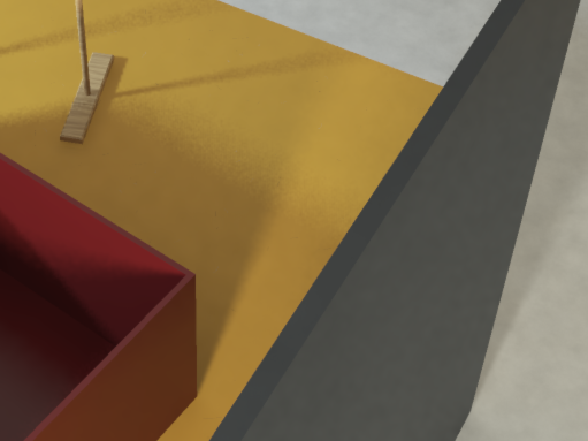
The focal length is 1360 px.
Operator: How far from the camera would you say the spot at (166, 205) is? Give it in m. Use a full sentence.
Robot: The spot at (166, 205) is at a depth of 1.66 m.
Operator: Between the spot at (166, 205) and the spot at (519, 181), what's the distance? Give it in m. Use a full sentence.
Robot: From the spot at (166, 205) to the spot at (519, 181) it is 0.46 m.
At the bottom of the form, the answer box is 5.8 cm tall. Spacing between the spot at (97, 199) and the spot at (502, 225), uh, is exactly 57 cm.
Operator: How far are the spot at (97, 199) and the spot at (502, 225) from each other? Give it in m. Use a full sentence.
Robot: The vector from the spot at (97, 199) to the spot at (502, 225) has a length of 0.57 m.
